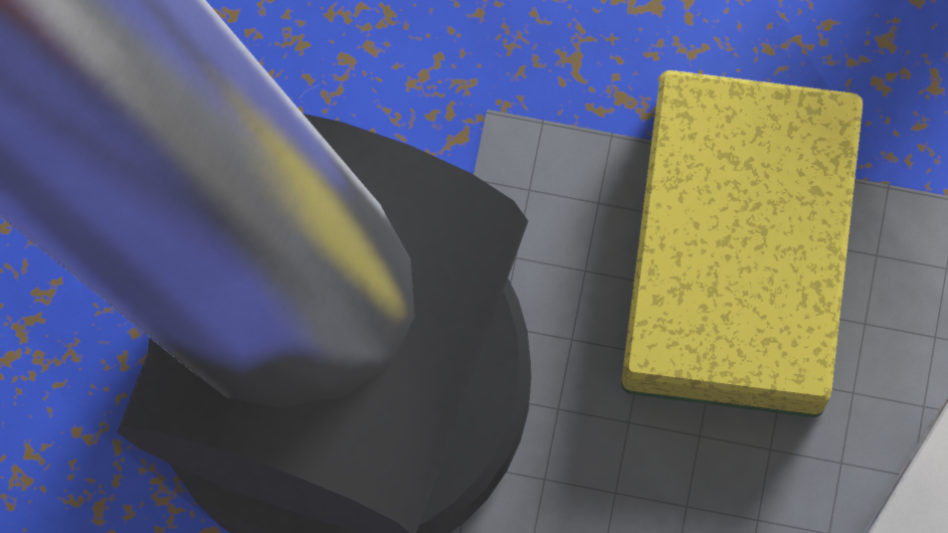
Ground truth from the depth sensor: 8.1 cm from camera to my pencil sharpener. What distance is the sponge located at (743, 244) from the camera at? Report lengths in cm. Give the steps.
Physical size ≈ 11.7 cm
Edge pixels: (724, 406), (764, 82)
Size in pixels = √((764 - 724)² + (406 - 82)²) = 326 px
Focal length ≈ 3270 px
Depth = focal length × physical size / size in pixels = 3270 × 11.7 / 326 = 117.4 cm
